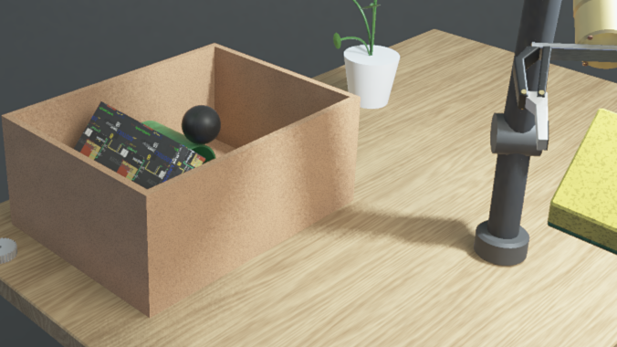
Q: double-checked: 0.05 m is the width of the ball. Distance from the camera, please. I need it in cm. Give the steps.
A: Physical span = 5.0 cm (your figure)
Edge pixels: (182, 124), (220, 124)
Span in pixels = 220 - 182 = 38 px
Focal length ≈ 930 px
Distance from the camera = focal length × physical span / span in pixels = 930 × 5.0 / 38 = 122.4 cm
